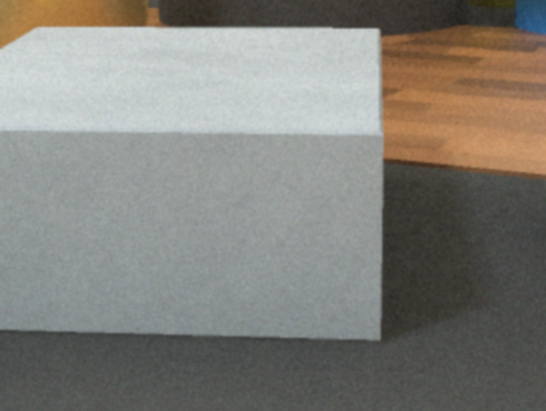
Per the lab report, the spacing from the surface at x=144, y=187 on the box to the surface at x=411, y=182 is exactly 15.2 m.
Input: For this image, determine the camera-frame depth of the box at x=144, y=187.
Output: Around 29 cm.
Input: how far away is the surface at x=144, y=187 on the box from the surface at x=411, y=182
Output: Roughly 15.2 cm. The 15.2 m figure must have the wrong number or unit.
